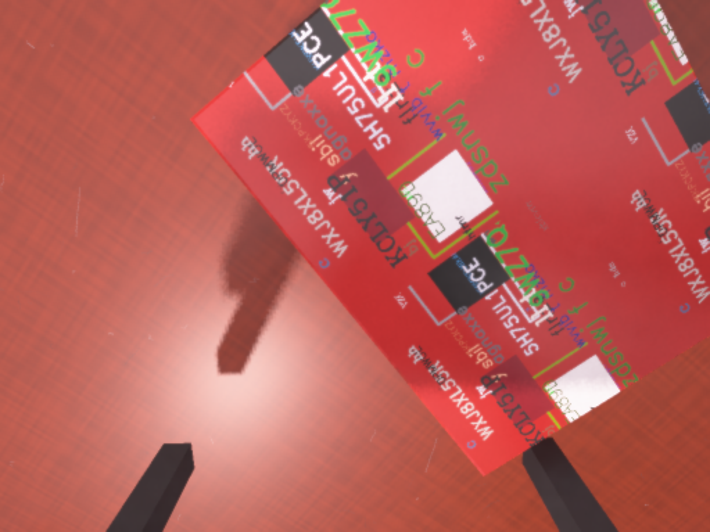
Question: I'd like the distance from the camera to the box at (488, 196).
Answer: 9.1 centimetres.

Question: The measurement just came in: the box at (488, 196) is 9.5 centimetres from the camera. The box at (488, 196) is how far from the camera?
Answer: 9.5 centimetres.

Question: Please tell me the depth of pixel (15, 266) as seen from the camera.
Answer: 15.1 centimetres.

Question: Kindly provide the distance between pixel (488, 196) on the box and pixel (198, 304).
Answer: 11.1 centimetres.

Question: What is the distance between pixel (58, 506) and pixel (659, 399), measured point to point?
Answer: 25.1 centimetres.

